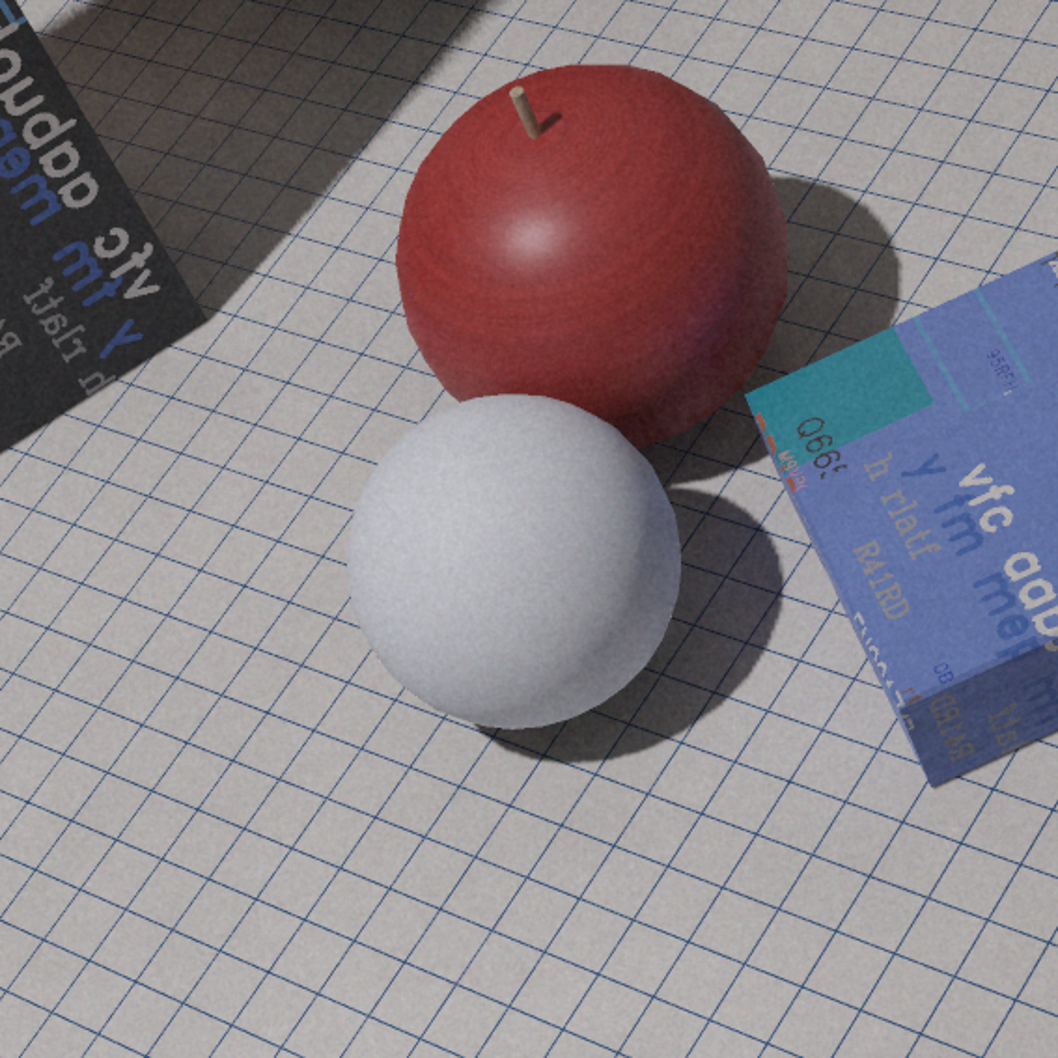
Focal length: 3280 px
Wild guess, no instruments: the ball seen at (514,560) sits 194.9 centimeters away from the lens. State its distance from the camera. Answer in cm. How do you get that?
True span ≈ 5.5 cm
Endpoints: (395, 444), (630, 678)
Span in pixels = √((630 - 395)² + (678 - 444)²) = 332 px
Depth = focal length · true span / span in pixels = 3280 · 5.5 / 332 = 54.3 cm
